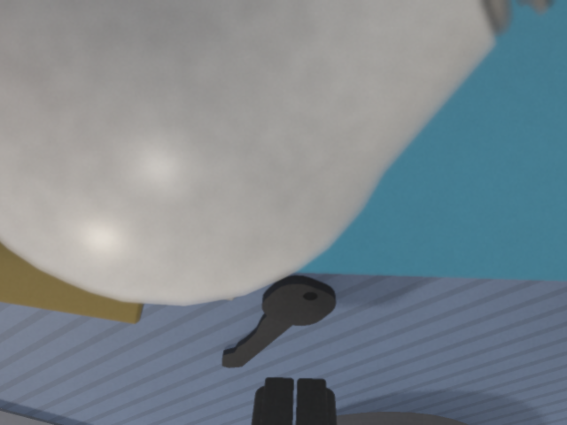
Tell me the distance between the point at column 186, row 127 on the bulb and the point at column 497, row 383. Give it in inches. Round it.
7
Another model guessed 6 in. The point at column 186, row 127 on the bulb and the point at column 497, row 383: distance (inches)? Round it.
7
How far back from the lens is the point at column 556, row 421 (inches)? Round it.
8
